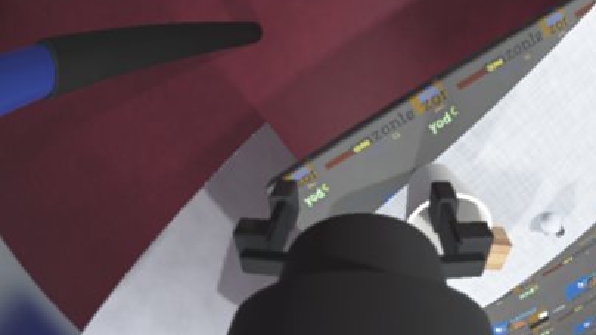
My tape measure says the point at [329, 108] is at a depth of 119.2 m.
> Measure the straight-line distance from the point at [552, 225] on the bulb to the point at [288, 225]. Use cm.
About 32.2 cm, straight-line.
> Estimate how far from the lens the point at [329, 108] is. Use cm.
119.2 m can't be right. It looks like about 119.2 cm.
